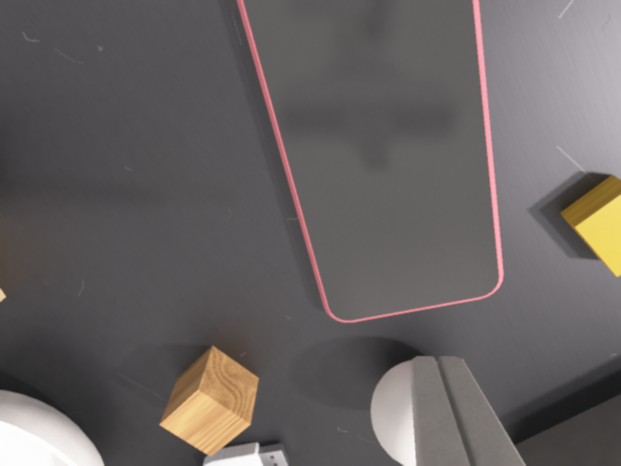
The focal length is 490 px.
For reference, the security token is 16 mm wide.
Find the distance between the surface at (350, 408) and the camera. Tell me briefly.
Its depth is about 230 mm.
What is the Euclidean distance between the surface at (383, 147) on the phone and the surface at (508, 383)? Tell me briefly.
My estimate is 128 mm.
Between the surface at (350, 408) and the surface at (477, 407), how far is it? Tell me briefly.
I'd say 141 mm.
